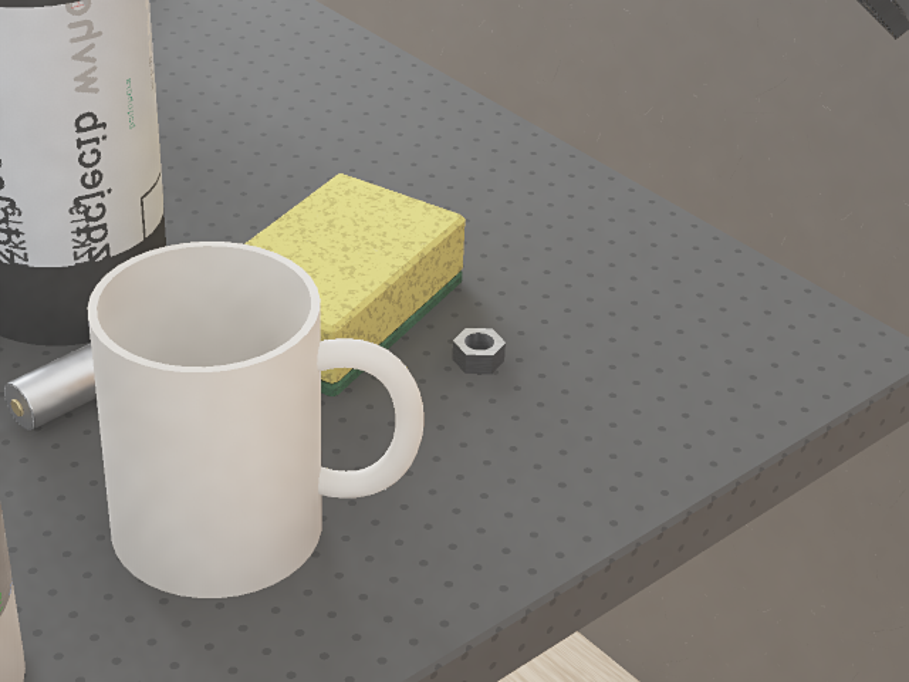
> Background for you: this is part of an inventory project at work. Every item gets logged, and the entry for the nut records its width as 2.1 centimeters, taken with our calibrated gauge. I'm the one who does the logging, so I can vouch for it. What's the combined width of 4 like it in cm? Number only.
8.4
